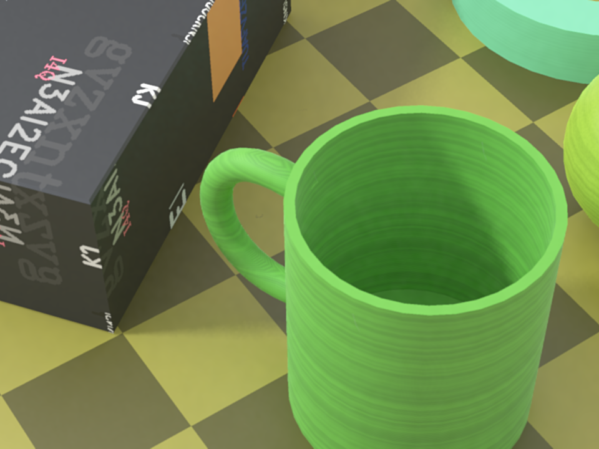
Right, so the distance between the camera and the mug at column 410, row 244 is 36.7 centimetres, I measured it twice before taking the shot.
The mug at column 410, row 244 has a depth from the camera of 36.7 centimetres.
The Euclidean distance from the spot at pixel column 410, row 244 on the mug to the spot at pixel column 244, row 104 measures 9.2 centimetres.
